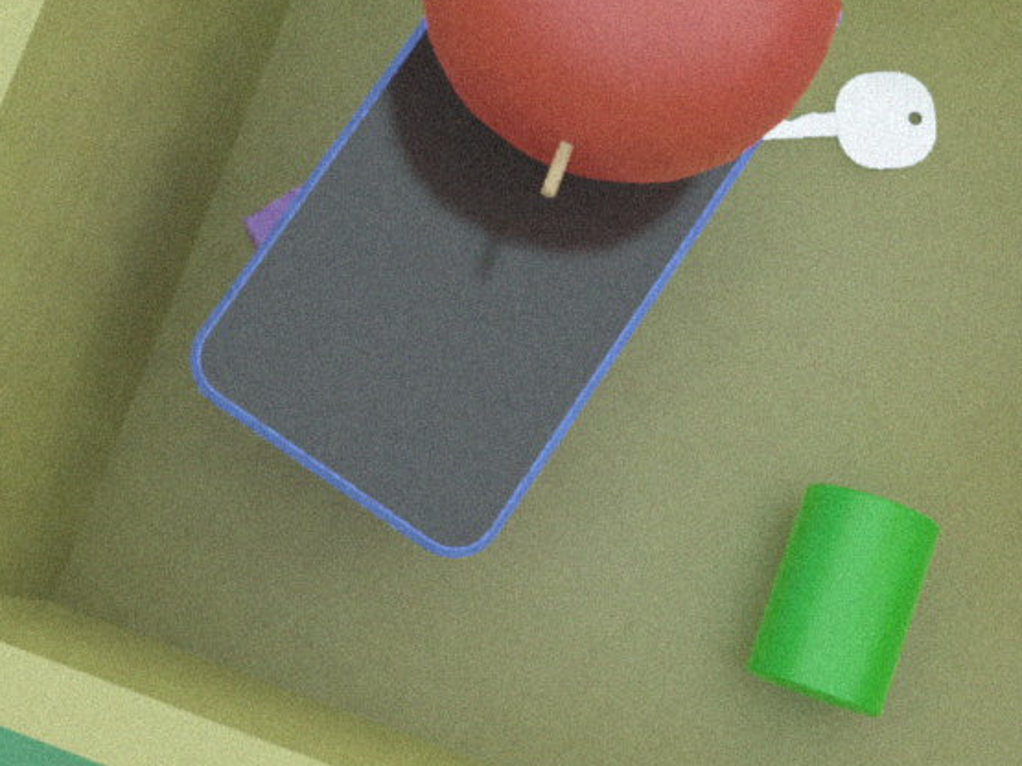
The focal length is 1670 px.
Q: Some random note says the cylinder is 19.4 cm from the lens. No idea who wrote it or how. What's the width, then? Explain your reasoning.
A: Distance from the camera ≈ 39.3 cm
Edge pixels: (778, 575), (911, 619)
Apparent size = √((911 − 778)² + (619 − 575)²) = 140 px
Physical size = distance from the camera × apparent size / focal length = 39.3 × 140 / 1670 = 3.3 cm
